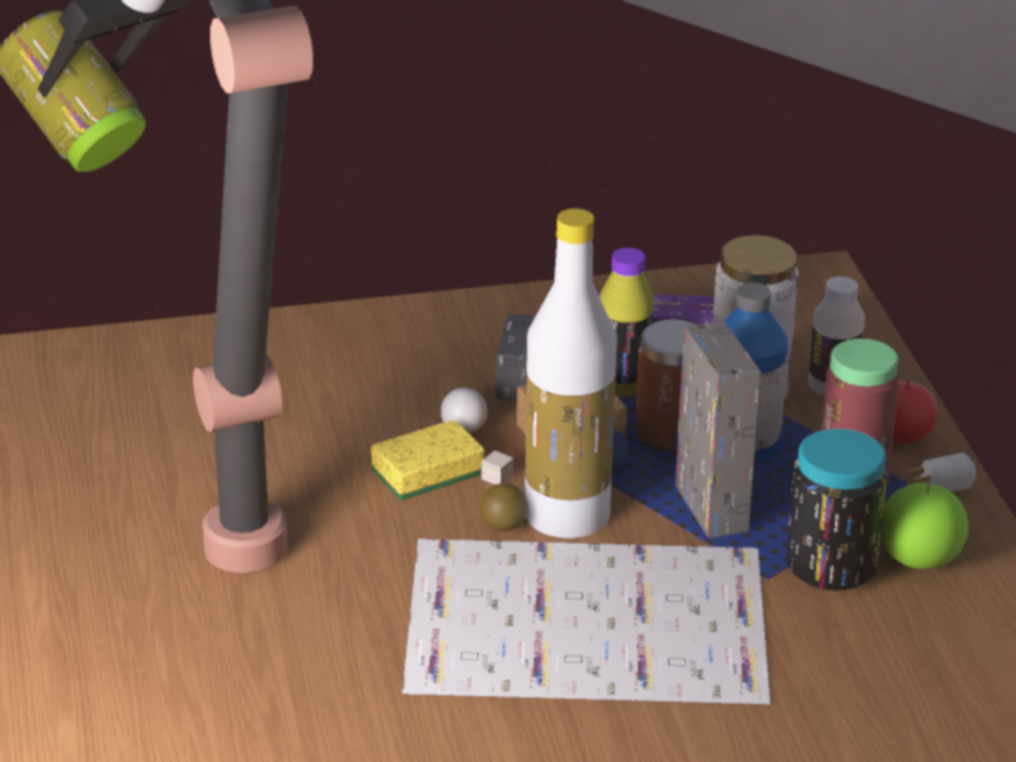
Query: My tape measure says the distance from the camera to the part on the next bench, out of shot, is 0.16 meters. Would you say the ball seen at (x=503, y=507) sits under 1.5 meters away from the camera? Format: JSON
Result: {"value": false}
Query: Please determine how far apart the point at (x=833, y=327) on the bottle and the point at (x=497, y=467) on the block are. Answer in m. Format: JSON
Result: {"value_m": 0.35}
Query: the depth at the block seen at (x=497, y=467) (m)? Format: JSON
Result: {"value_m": 2.38}
